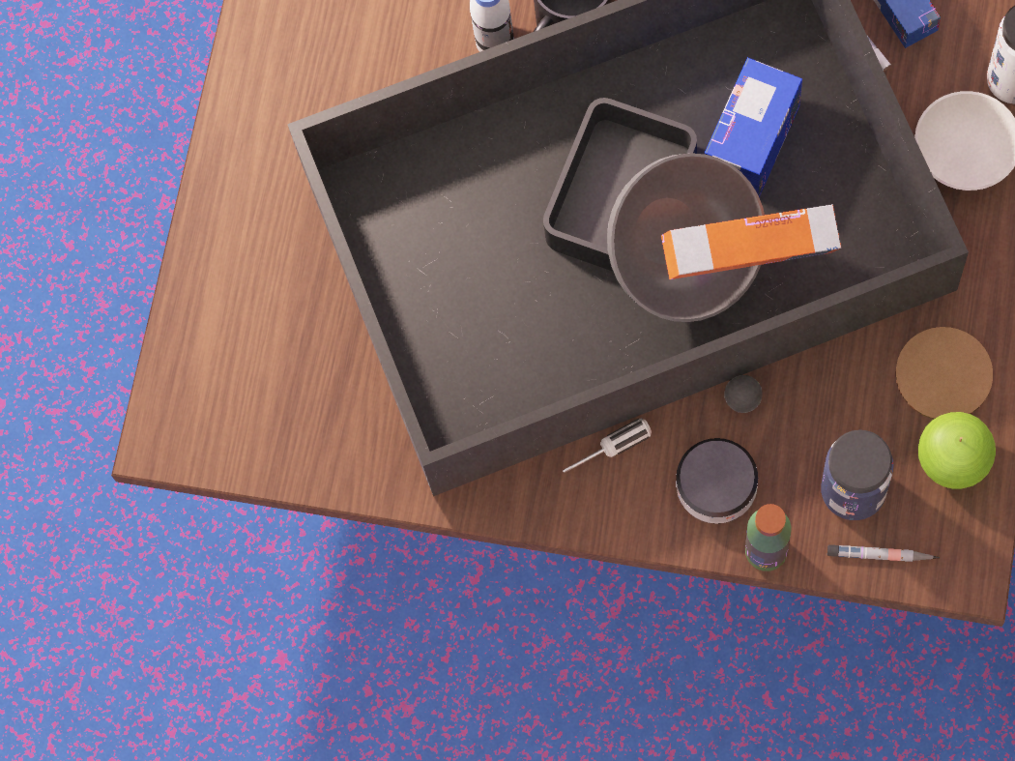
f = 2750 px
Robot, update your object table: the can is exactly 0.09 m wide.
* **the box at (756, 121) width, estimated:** 0.08 m
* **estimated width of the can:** 0.09 m
